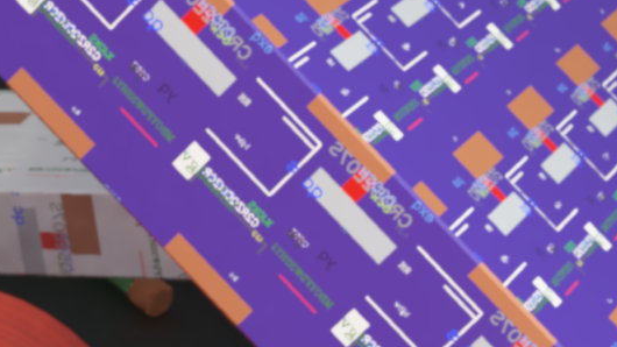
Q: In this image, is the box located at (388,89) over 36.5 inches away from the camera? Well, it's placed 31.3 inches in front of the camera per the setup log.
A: Nope.
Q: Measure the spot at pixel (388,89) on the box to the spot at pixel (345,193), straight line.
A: 1.3 inches.
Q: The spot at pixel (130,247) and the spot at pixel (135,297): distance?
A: 1.7 inches.
